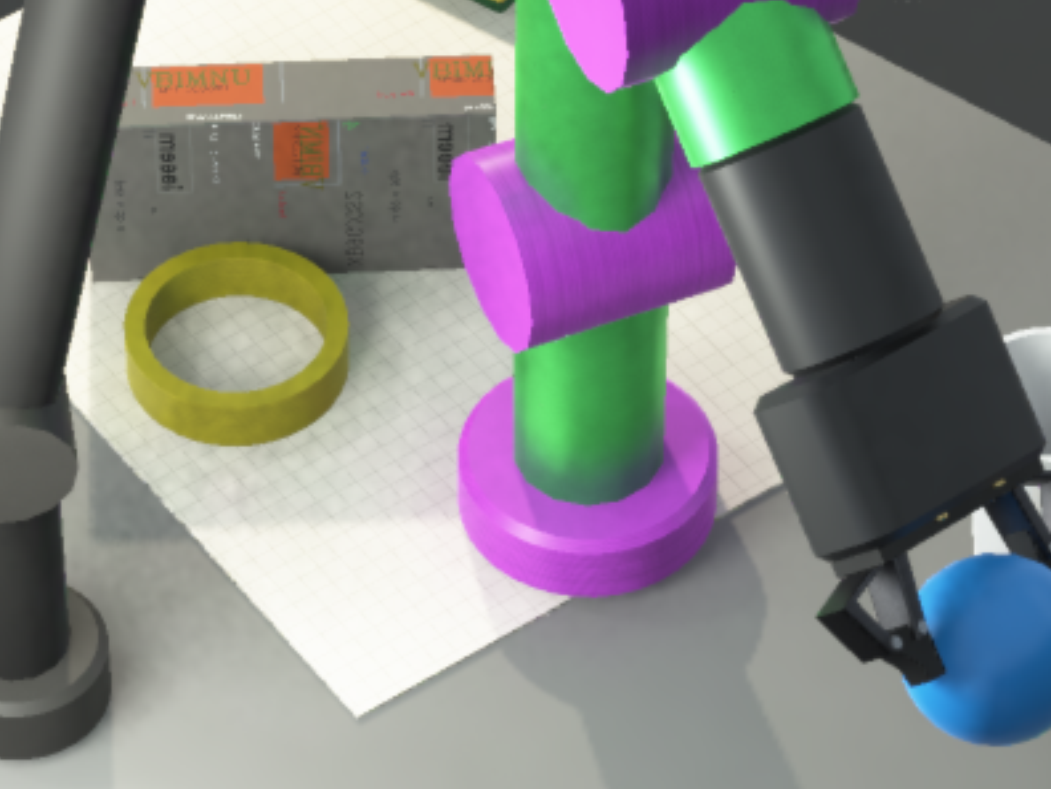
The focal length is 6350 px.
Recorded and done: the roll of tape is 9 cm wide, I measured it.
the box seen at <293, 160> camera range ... 257 cm
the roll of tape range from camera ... 254 cm
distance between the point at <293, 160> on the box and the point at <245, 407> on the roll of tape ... 11 cm
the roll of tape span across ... 9 cm
